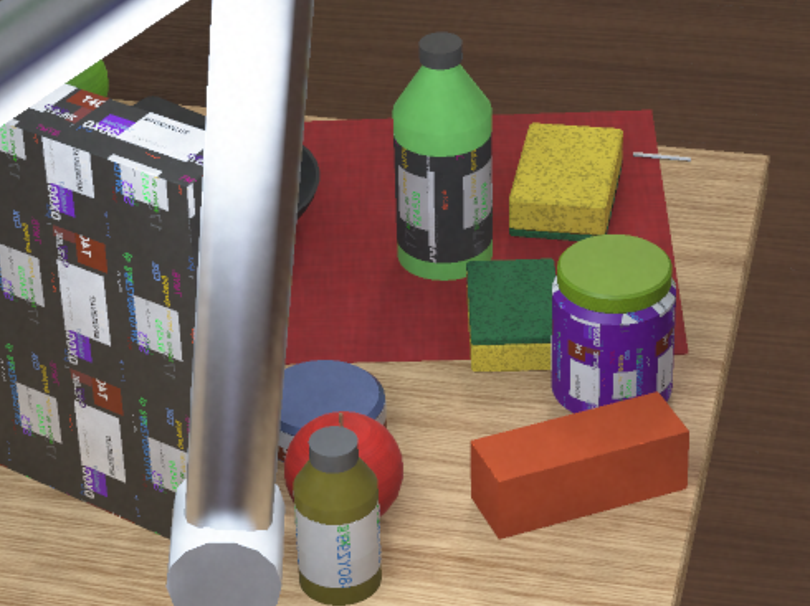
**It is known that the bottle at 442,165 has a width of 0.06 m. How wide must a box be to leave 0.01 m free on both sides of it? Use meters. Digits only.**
0.08

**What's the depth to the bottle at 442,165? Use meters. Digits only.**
1.69

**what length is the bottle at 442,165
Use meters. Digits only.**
0.16

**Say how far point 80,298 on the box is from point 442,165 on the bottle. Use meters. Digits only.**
0.3

